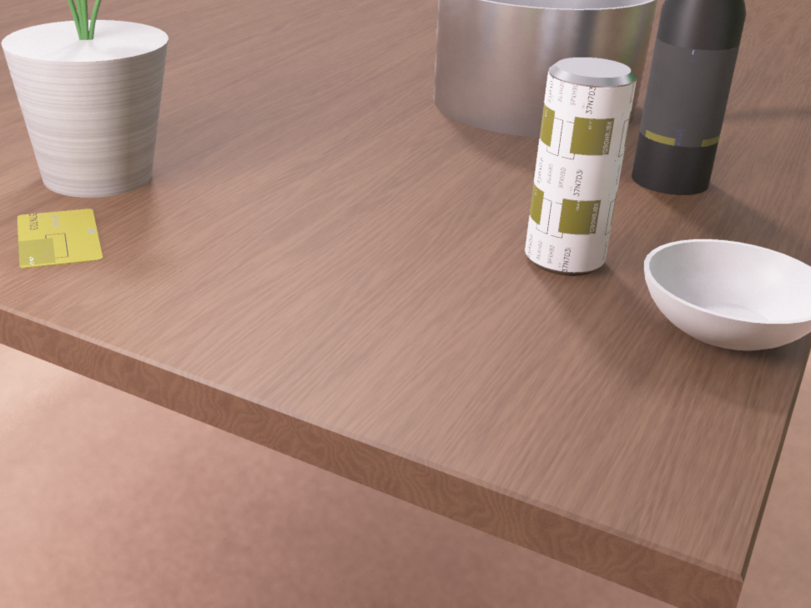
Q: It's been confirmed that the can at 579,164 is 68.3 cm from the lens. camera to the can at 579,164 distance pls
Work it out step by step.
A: Depth = 68.3 cm (from the question)
So the depth is 68.3 cm.
